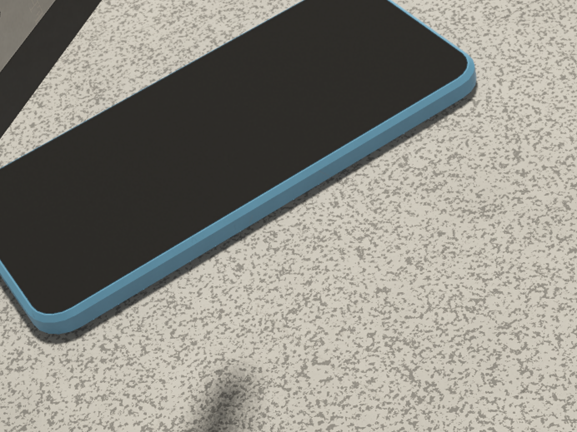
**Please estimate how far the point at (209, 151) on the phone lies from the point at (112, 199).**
Around 33 mm.

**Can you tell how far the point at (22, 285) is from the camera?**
Close to 388 mm.

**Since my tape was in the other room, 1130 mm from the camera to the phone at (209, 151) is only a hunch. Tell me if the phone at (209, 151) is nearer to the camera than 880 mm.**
Yep

